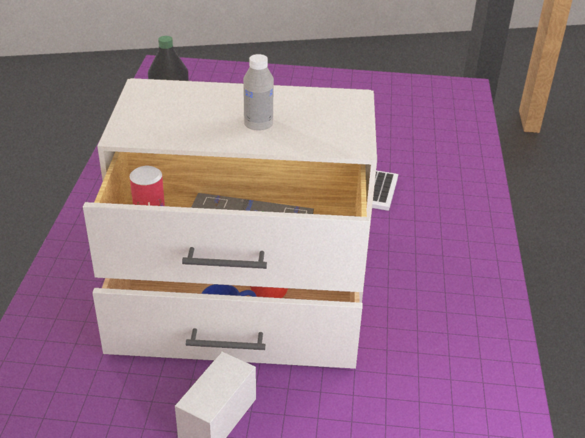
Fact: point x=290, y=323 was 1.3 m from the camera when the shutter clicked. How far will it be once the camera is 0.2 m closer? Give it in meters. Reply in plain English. It works out to 1.1 m.
